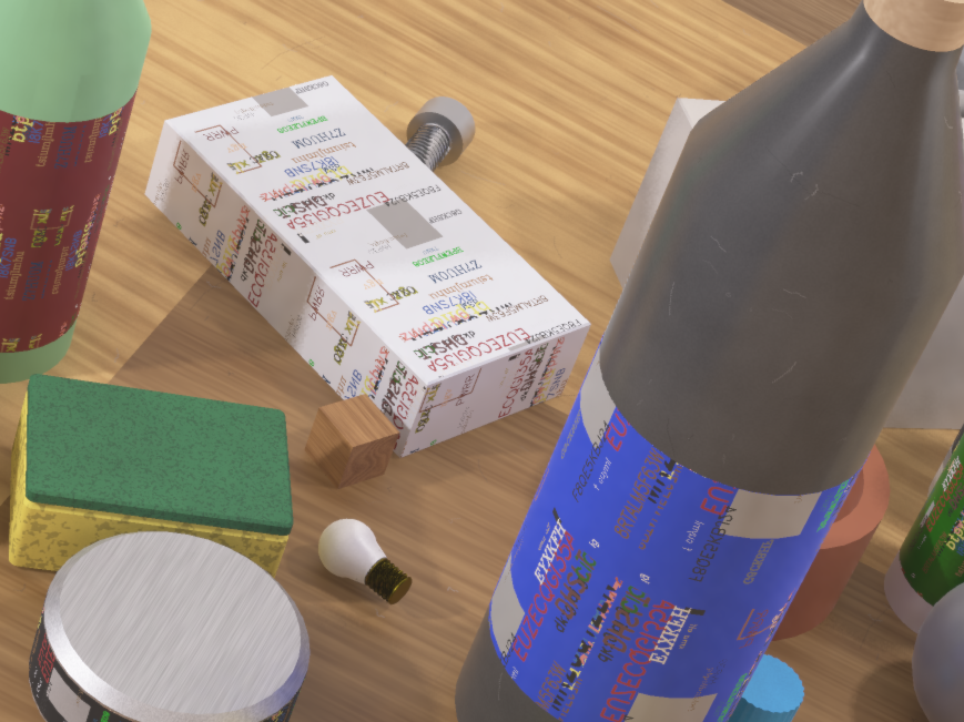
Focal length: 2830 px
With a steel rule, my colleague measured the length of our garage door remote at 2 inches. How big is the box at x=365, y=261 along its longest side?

Approximately 6.5 inches.

